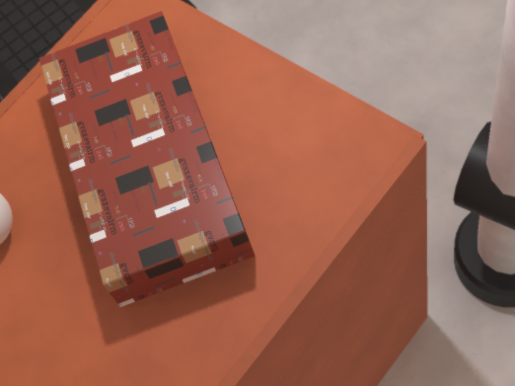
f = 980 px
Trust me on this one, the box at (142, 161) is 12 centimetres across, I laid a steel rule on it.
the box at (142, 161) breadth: 12 centimetres
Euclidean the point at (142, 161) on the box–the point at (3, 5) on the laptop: 83.9 centimetres
